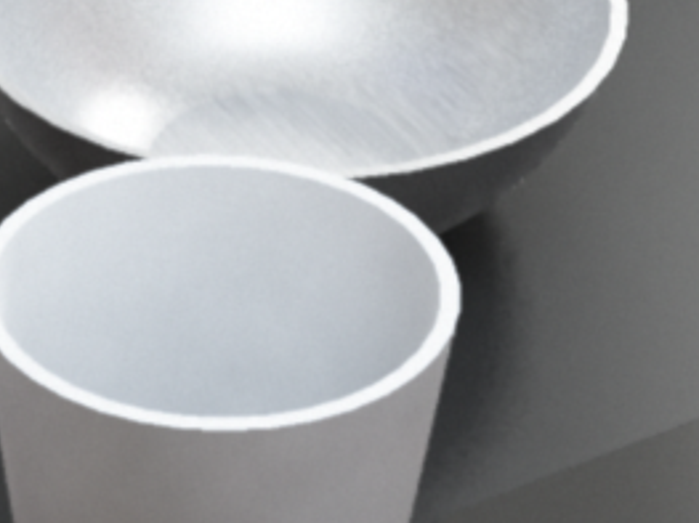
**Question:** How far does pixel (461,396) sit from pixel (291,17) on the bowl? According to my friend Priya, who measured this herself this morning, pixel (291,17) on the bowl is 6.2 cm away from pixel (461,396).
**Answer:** 6.2 cm

